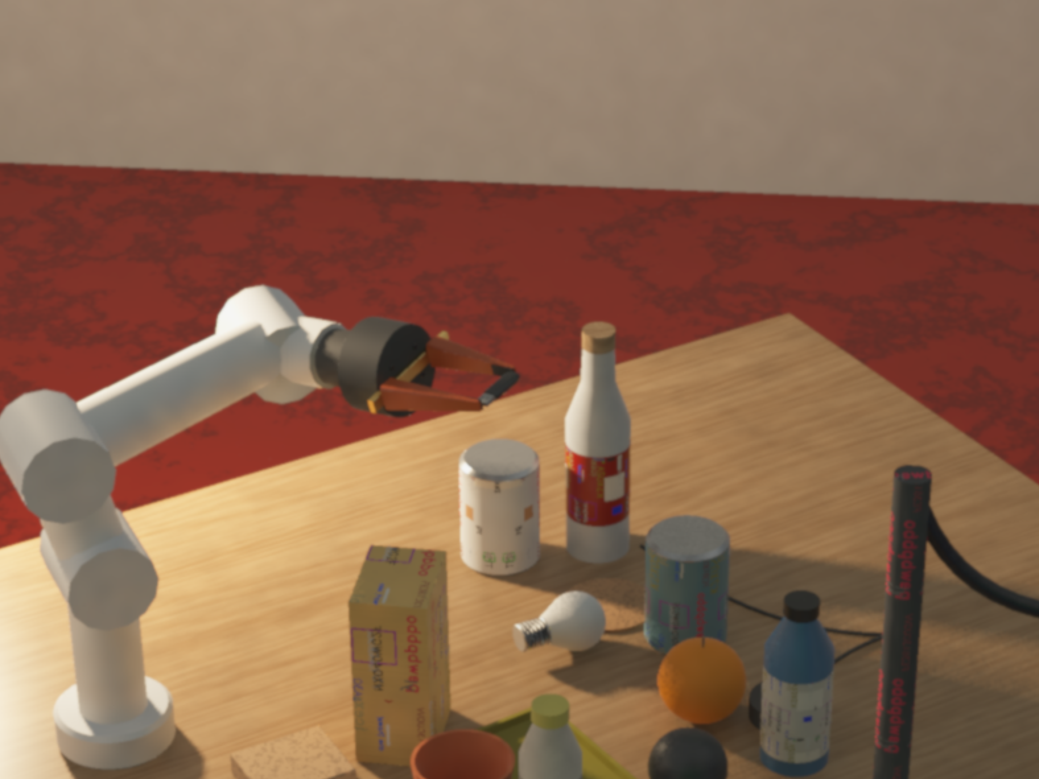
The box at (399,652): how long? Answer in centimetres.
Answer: Approx. 18 centimeters.
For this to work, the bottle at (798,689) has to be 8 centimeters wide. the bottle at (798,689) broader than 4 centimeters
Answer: Yep.
